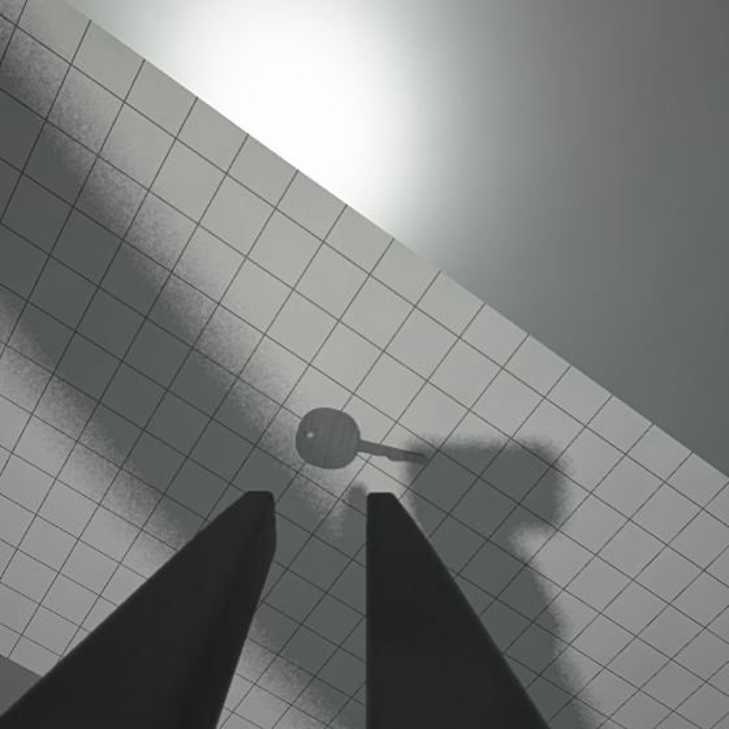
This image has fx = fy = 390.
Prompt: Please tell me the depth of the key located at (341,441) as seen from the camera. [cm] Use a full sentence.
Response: Along the camera's viewing axis, the key located at (341,441) is 17.1 cm out.

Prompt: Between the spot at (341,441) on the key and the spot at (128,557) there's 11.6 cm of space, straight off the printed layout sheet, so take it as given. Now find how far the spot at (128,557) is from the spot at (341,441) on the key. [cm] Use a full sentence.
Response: In the real scene, the spot at (341,441) on the key and the spot at (128,557) are separated by 11.6 cm, point to point.

